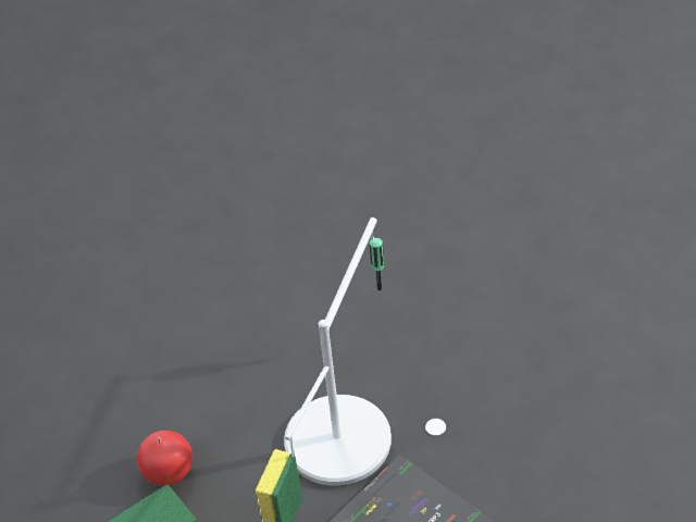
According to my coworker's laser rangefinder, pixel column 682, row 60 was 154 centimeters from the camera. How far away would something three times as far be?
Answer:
It works out to 462 centimeters.
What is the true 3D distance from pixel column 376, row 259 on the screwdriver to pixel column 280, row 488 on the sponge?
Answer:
It comes to 23 centimeters.
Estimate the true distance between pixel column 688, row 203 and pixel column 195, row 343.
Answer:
I get 51 centimeters.
